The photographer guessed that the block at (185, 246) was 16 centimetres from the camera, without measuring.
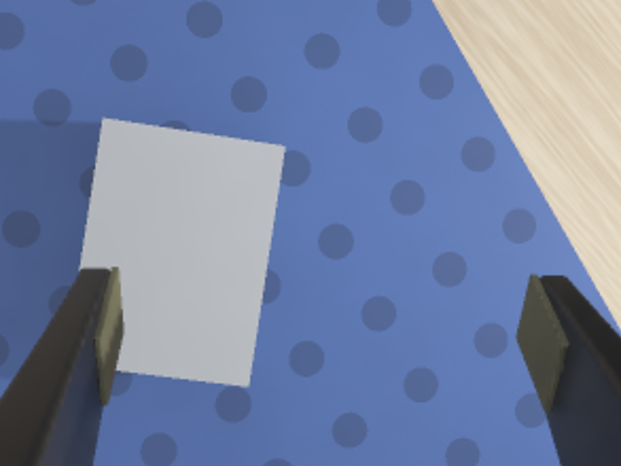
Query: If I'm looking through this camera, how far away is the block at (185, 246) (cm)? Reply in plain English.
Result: The block at (185, 246) has a depth from the camera of 28.3 centimetres.
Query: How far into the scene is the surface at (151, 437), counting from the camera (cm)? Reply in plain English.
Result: The camera is separated from the surface at (151, 437) by 33.1 centimetres.
